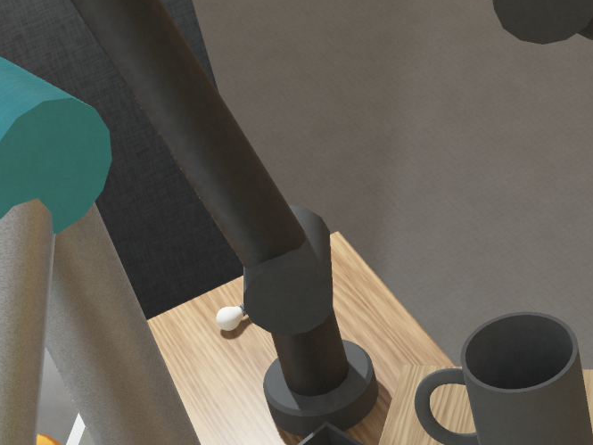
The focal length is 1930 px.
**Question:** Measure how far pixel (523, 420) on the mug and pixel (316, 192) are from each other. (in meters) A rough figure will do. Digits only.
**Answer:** 2.19

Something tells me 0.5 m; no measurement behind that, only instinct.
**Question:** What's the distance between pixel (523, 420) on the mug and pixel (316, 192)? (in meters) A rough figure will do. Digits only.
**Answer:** 2.19

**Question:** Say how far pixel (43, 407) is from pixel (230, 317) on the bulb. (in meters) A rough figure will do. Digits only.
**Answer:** 0.27

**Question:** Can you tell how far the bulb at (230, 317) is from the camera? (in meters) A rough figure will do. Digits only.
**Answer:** 1.88

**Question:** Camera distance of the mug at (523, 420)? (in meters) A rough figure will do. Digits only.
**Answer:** 1.2

